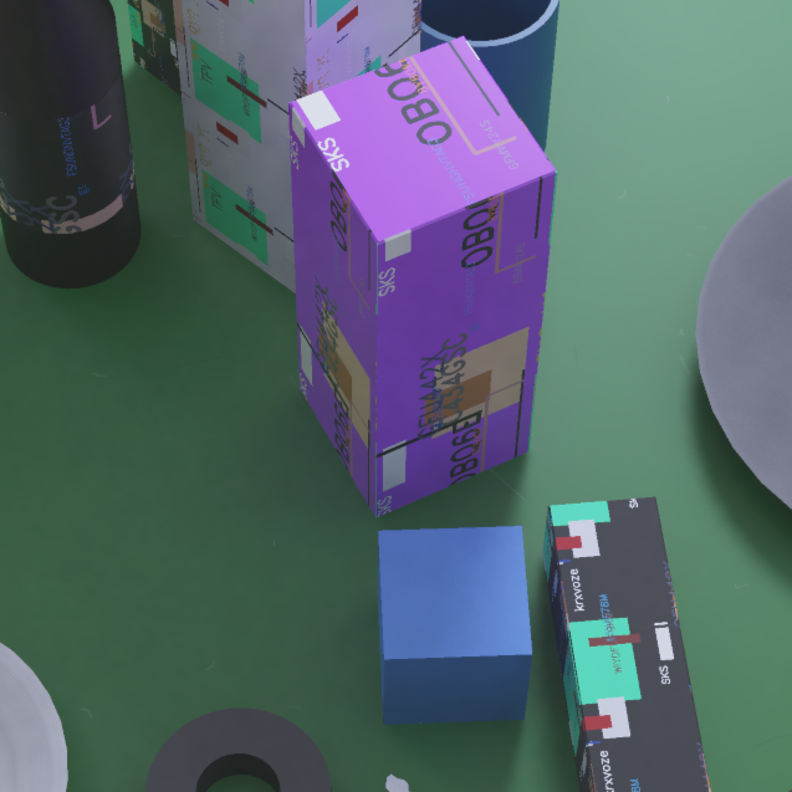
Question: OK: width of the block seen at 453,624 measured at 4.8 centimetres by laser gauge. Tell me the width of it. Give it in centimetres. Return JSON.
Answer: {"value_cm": 4.8}

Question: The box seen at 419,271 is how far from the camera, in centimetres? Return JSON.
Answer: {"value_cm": 78.3}

